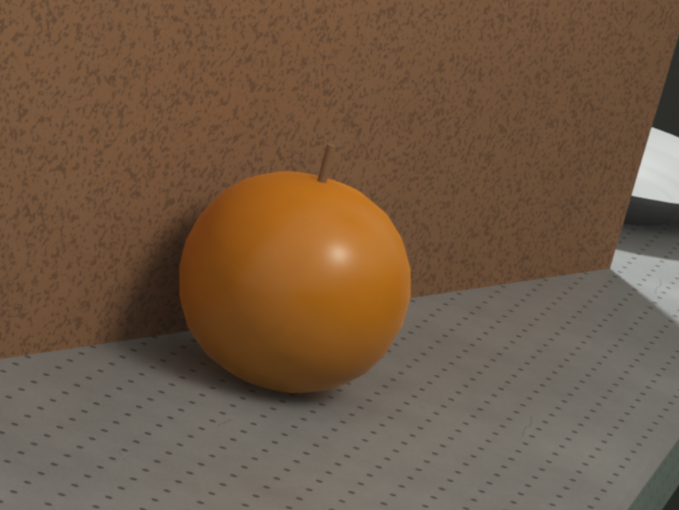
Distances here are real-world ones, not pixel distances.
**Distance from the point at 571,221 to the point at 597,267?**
That's roughly 3.3 centimetres.

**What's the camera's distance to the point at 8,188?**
Somewhere near 78.4 centimetres.

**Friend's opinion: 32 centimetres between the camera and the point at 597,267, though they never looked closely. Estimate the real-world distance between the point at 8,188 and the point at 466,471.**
Somewhere around 14 centimetres.

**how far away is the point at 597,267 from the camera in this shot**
It's about 106.2 centimetres away.

